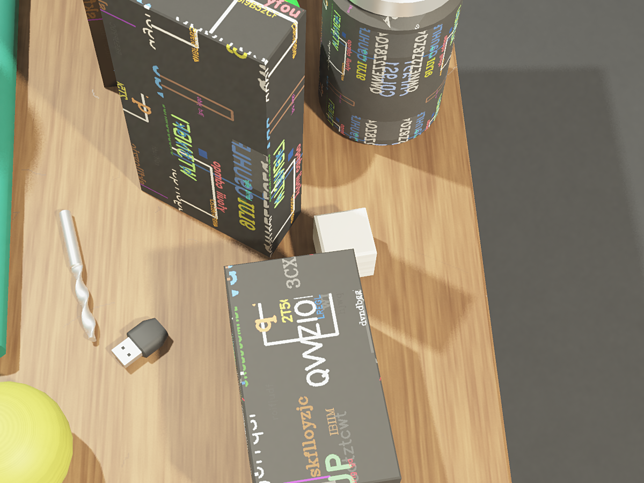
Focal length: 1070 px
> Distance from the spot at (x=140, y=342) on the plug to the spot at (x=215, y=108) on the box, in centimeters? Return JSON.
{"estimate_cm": 14.4}
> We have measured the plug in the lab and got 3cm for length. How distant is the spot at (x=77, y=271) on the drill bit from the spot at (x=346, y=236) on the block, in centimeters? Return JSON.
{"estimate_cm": 15.4}
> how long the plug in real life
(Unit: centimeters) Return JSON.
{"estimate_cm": 3}
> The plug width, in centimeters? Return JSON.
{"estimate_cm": 1.8}
